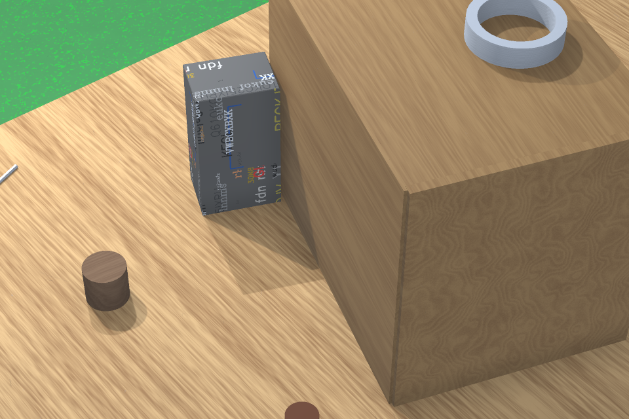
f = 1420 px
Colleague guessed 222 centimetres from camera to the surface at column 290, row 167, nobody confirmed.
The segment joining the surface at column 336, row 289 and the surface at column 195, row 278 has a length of 16 centimetres.
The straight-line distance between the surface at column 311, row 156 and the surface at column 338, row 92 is 16 centimetres.
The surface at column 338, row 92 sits 135 centimetres from the camera.
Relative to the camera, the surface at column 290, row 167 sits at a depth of 159 centimetres.
